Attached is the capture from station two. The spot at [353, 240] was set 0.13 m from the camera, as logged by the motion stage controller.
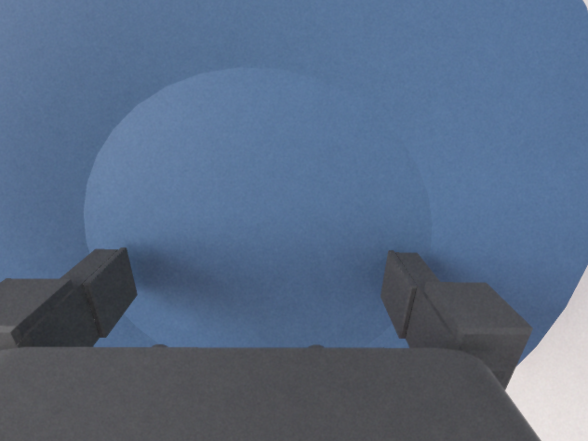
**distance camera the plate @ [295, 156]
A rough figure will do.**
The camera is 0.11 m from the plate @ [295, 156].

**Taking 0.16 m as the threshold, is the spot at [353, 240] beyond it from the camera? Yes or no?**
No

